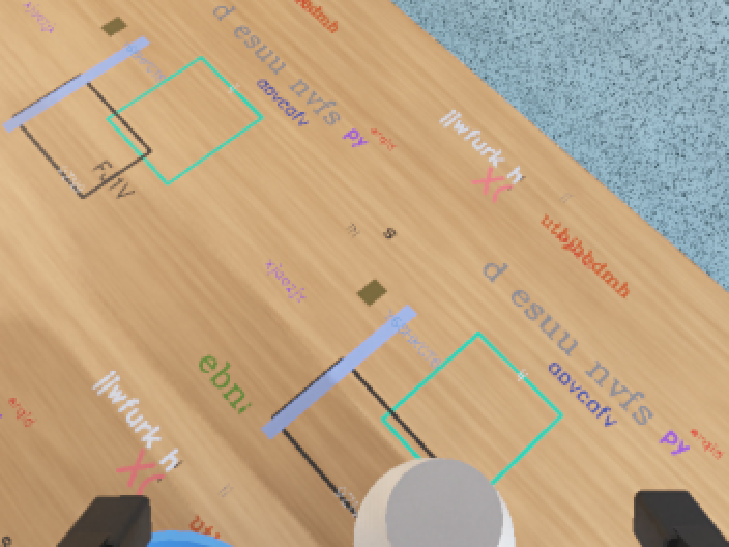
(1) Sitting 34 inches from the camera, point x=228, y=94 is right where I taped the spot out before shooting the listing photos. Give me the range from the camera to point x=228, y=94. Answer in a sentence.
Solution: No need to estimate: it's 34 inches.
